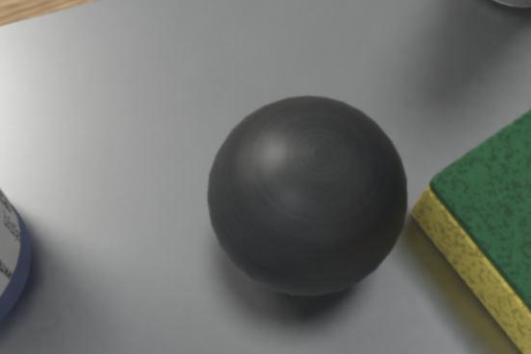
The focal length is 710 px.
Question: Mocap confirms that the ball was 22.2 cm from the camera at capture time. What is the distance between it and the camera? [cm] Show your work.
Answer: Distance ~ 22.2 cm (your figure)
There's nothing to calculate: the depth is 22.2 cm.
